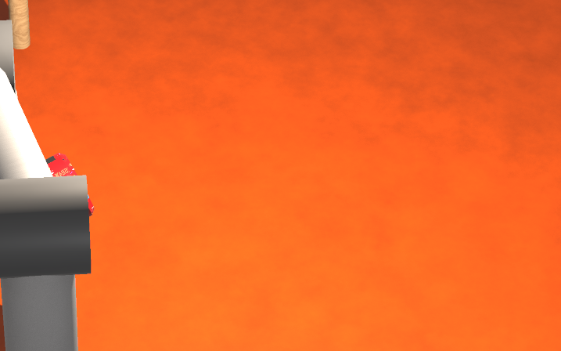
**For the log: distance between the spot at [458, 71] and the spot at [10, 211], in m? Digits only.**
1.21

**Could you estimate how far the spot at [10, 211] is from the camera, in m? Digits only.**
2.17

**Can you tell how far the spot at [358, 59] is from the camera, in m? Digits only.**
3.26

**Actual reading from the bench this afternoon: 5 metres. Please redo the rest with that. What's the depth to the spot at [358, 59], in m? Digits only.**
5

